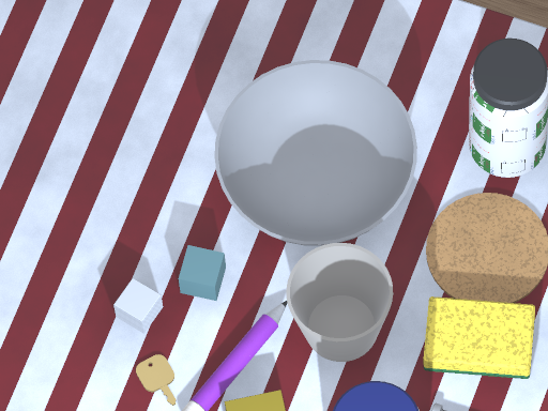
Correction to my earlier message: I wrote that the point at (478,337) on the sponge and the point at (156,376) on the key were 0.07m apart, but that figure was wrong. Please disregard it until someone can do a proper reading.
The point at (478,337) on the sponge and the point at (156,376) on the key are 0.27m apart.
